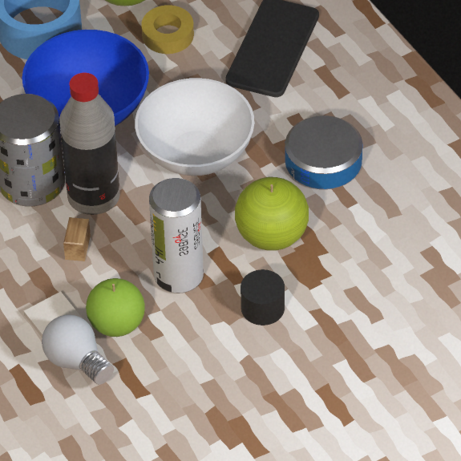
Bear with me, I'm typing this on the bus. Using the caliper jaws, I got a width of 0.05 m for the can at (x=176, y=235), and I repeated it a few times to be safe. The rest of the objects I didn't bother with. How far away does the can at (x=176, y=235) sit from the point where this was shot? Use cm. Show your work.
Physical size: about 5.0 cm, as given
Edges: (152, 236), (201, 234)
Size in the image = sqrt((201 - 152)^2 + (236 - 234)^2) = 49 px
Focal length: about 2530 px
Distance = focal length * physical size / size in the image = 2530 * 5.0 / 49 = 258.2 cm
